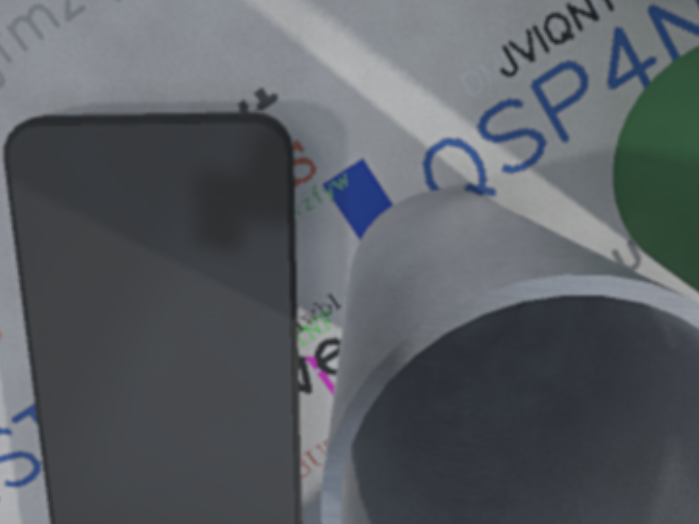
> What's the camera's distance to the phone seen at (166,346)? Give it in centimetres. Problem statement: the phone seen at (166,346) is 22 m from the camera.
It looks closer to 21.8 cm, so I'd double-check that 22 m.
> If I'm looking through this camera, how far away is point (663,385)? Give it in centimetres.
15.9 cm
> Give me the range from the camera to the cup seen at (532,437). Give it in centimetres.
19.1 cm
